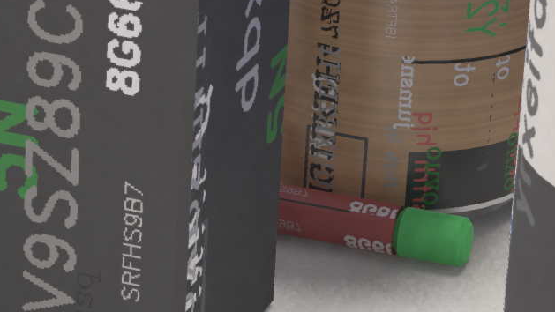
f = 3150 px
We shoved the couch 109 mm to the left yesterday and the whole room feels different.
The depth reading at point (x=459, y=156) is 536 mm.
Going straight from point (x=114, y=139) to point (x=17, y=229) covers 23 mm.
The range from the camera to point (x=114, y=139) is 463 mm.
